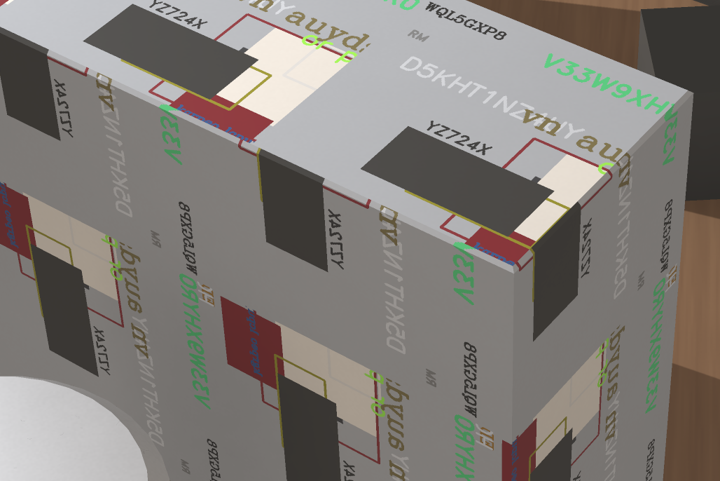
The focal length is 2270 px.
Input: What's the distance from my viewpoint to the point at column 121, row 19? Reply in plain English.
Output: The point at column 121, row 19 is at a depth of 18 inches.
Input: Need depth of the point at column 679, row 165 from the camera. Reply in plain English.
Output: The range from the camera to the point at column 679, row 165 is 17 inches.
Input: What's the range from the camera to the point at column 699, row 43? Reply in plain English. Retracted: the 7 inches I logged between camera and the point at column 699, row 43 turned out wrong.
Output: The range from the camera to the point at column 699, row 43 is 25 inches.
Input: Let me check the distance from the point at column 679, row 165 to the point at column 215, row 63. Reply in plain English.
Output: In the real scene, the point at column 679, row 165 and the point at column 215, row 63 are separated by 4 inches, point to point.
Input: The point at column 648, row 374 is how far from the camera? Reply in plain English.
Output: In camera coordinates, the point at column 648, row 374 has a depth of 19 inches.
